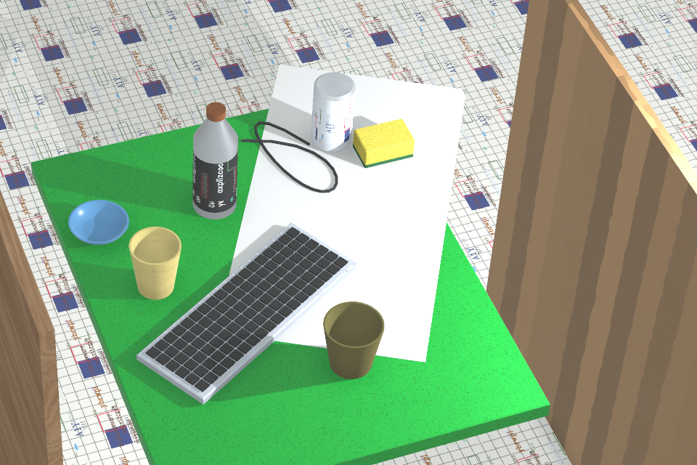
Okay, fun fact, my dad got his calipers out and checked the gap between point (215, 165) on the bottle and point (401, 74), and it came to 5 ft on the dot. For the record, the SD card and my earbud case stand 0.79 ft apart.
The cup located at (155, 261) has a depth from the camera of 12 ft.
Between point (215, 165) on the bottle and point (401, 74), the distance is 5 ft.
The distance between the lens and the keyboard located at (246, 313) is 12 ft.
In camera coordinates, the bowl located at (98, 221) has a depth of 12 ft.
